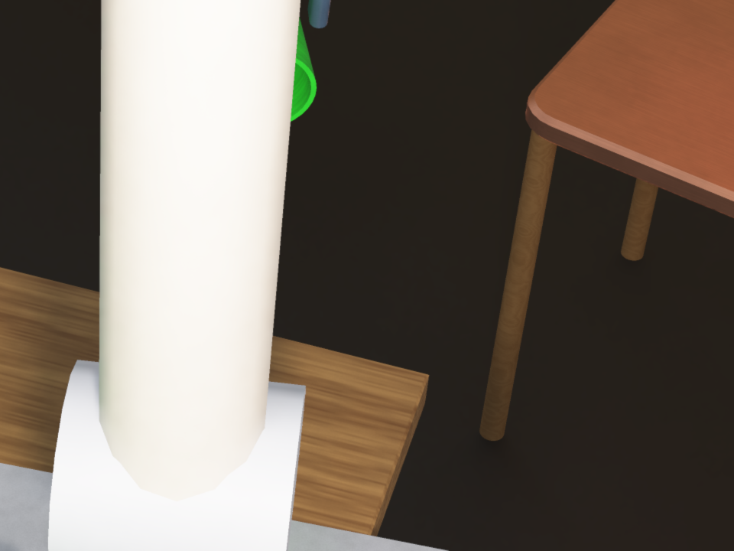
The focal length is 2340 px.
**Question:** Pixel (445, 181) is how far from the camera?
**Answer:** 297.8 cm

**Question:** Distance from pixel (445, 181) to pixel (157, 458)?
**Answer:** 186.7 cm

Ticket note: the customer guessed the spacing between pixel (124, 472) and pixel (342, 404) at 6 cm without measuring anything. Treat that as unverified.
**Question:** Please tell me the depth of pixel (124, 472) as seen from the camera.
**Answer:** 115.3 cm

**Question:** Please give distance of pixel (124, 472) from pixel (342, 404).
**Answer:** 34.9 cm

